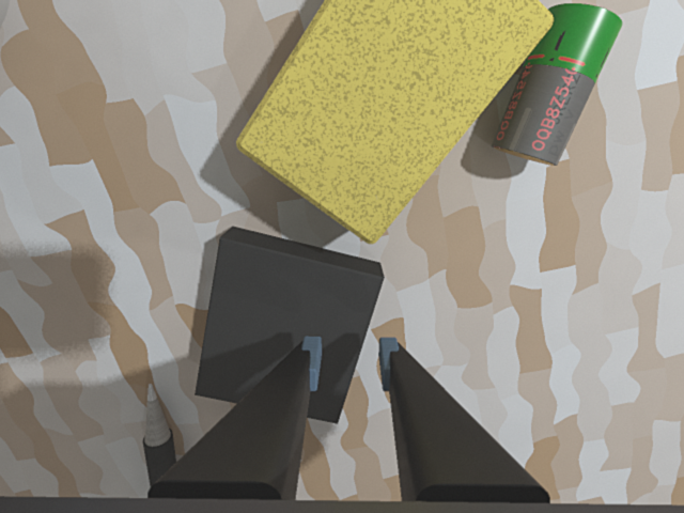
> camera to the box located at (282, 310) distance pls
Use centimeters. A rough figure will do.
16
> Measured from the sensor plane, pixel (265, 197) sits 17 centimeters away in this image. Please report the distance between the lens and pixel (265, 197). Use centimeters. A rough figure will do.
17
